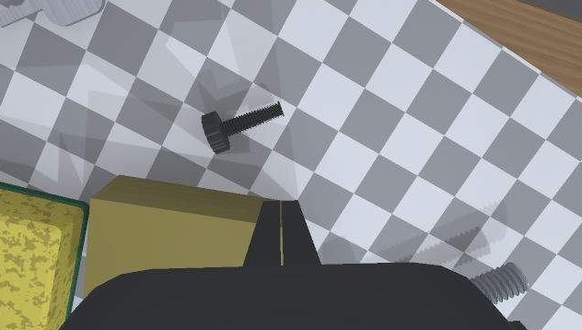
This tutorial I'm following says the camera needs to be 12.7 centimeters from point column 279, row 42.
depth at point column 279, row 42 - 17.6 centimeters
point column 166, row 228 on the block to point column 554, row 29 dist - 20.4 centimeters
